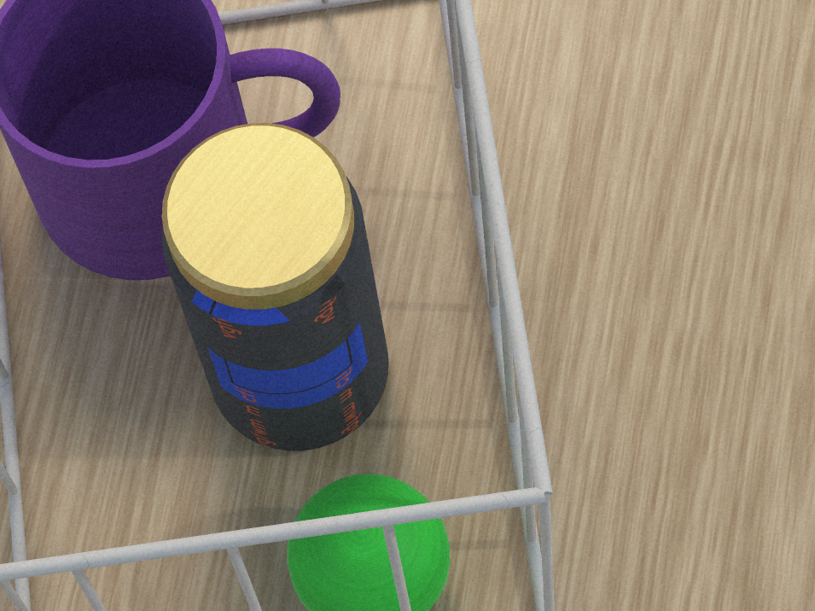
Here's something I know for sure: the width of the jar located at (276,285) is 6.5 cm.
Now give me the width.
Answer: 6.5 cm
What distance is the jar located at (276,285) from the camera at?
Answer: 86 cm
